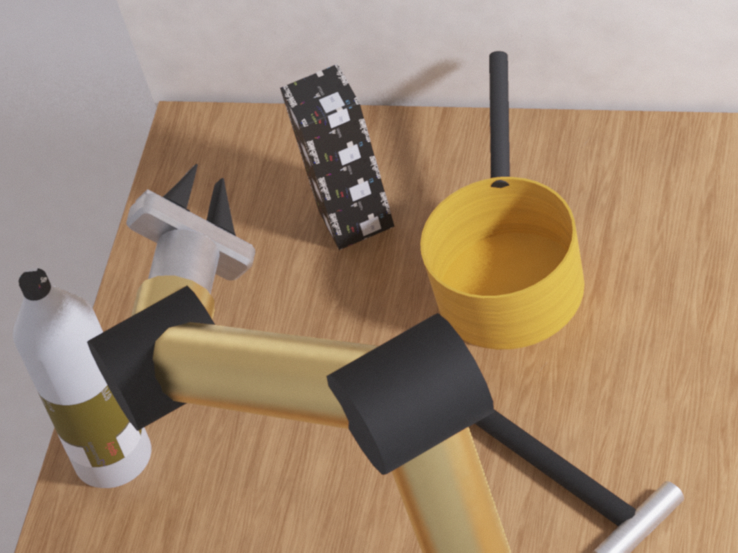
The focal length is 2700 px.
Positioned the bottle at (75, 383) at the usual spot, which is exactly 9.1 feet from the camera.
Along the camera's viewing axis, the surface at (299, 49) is 10.4 feet out.
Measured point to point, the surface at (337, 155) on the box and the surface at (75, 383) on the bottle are 1.3 feet apart.
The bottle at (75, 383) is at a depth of 9.1 feet.
